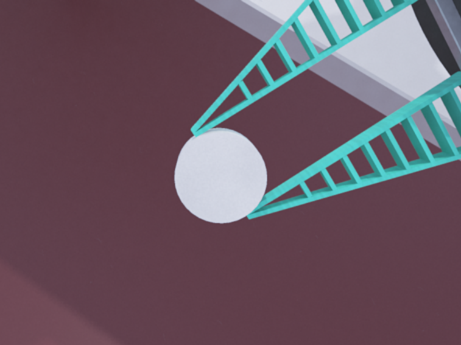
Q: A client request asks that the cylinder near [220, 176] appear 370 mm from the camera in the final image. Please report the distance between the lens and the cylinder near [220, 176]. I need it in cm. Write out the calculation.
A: True span ≈ 3.3 cm
Opposite edges: (186, 142), (253, 209)
Span in pixels = √((253 - 186)² + (209 - 142)²) = 95 px
Focal length ≈ 650 px
Distance from the camera = focal length · true span / span in pixels = 650 · 3.3 / 95 = 22.6 cm
